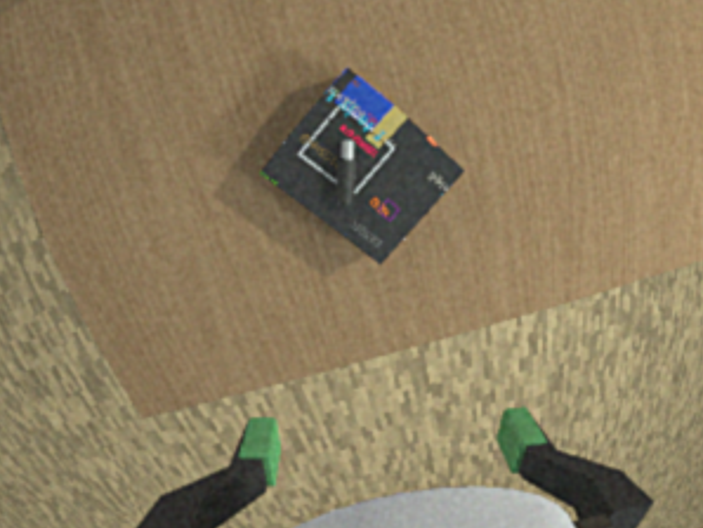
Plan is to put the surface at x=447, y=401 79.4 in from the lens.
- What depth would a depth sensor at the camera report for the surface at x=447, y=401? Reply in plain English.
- The surface at x=447, y=401 sits 59.9 in from the camera.
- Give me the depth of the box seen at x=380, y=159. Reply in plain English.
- The range from the camera to the box seen at x=380, y=159 is 10.8 in.
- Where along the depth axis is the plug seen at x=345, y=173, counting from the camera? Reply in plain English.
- Along the camera's viewing axis, the plug seen at x=345, y=173 is 10.4 in out.
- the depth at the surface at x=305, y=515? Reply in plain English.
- The surface at x=305, y=515 sits 66 in from the camera.
